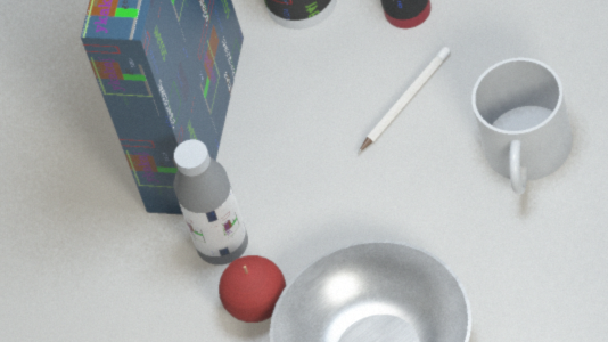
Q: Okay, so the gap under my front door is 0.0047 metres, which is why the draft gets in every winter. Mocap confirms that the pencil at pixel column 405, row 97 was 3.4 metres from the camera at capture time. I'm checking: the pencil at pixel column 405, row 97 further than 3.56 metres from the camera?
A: no
